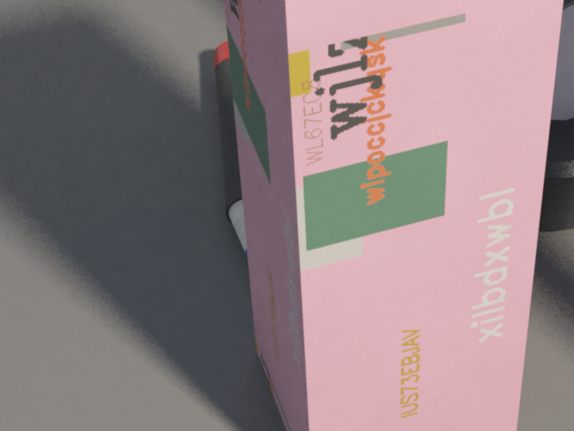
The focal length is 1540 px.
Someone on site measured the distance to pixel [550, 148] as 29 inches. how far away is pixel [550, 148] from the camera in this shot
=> 29 inches
